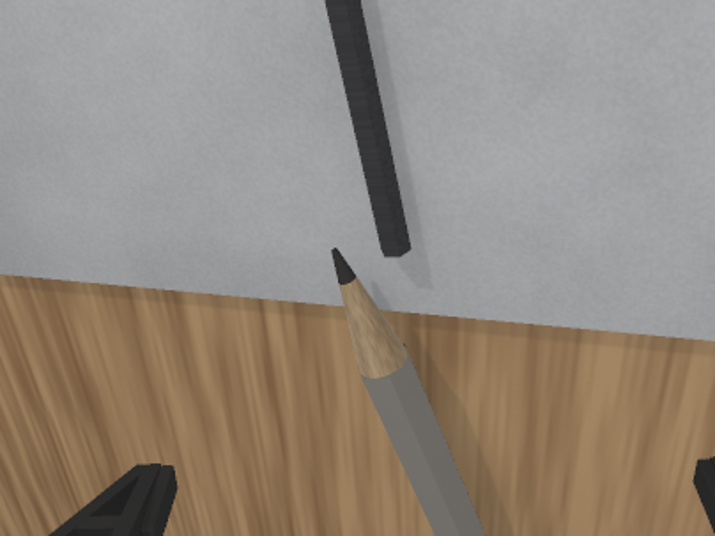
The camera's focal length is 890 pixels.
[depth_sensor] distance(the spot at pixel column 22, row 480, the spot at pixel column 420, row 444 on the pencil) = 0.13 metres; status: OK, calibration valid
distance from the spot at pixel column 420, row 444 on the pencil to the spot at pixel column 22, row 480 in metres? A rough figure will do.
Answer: 0.13 metres
